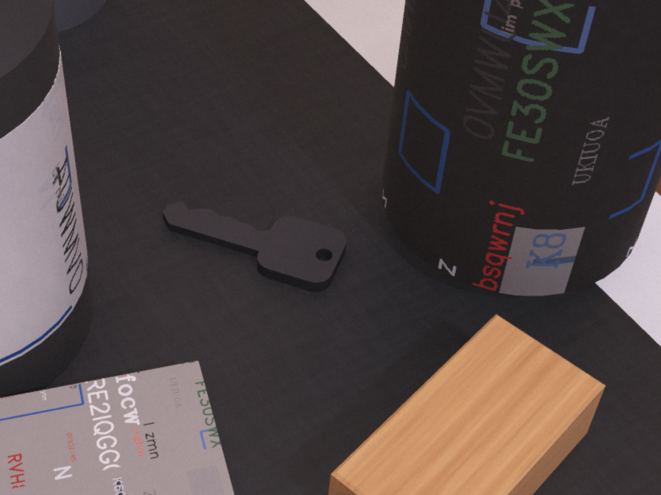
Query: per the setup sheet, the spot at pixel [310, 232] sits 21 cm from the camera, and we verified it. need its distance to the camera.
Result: 21 cm
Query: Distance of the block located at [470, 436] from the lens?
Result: about 16.9 cm
